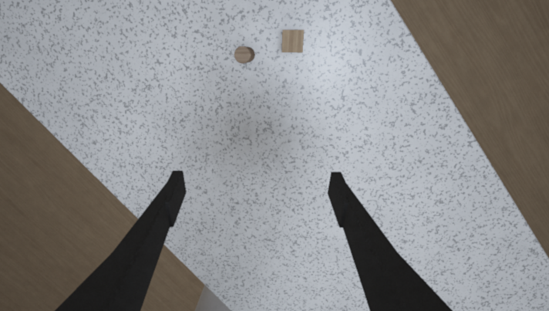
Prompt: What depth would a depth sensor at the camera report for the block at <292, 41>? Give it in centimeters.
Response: 32.1 cm.

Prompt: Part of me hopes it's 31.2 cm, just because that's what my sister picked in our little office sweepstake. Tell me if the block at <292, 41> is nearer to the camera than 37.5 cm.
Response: Yes.

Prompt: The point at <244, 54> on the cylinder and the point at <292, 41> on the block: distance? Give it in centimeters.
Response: 6.1 cm.

